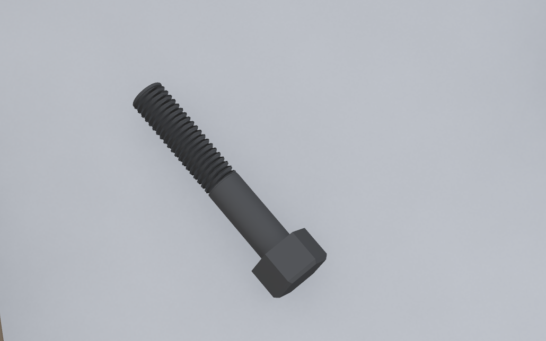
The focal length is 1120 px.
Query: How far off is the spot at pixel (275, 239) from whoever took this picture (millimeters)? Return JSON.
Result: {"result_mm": 286}
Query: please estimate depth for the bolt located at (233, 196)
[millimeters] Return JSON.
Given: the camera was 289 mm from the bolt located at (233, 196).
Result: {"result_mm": 289}
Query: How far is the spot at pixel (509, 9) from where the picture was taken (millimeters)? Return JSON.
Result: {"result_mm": 318}
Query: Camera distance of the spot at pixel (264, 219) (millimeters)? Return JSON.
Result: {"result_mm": 288}
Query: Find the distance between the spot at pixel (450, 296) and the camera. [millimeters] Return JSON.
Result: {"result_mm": 296}
